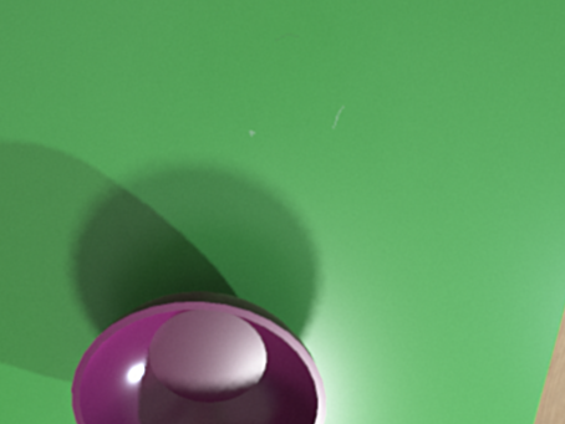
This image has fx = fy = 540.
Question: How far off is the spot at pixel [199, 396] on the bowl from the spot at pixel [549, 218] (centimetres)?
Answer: ~16.5 centimeters

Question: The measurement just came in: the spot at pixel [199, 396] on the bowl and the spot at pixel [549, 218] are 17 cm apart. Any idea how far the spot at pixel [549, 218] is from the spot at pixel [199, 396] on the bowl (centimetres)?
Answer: 17 centimeters

